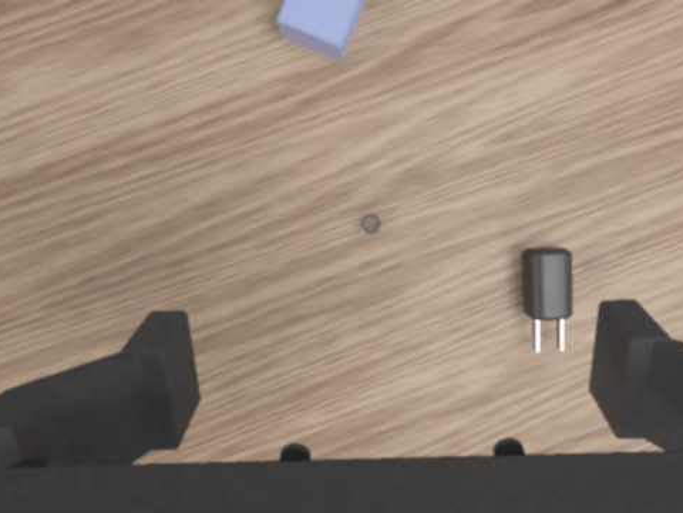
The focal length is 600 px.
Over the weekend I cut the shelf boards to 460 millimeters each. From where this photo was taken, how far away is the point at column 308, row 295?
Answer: ~314 millimeters
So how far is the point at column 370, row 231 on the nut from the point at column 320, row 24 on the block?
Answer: ~101 millimeters
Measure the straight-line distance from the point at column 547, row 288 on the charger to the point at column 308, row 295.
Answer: ~122 millimeters
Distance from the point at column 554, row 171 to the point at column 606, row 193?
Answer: ~31 millimeters
